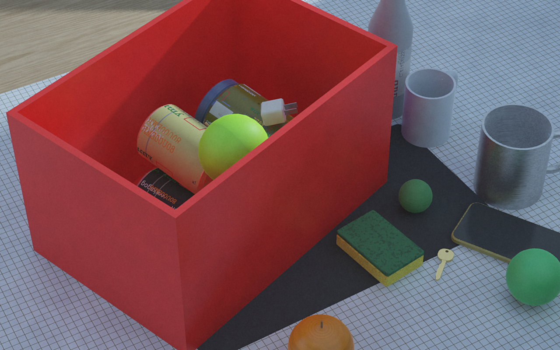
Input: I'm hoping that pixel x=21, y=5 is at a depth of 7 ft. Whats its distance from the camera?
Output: 10 ft
